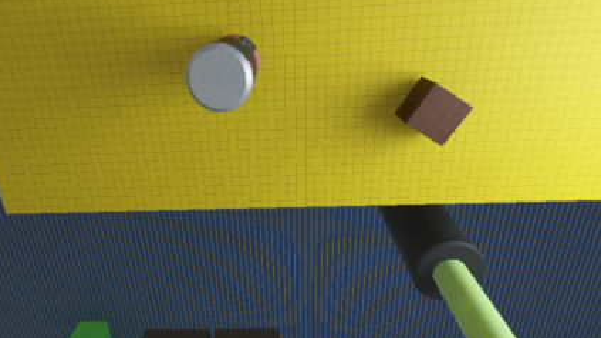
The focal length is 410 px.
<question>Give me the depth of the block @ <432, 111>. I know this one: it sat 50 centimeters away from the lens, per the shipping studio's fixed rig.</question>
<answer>50 centimeters</answer>
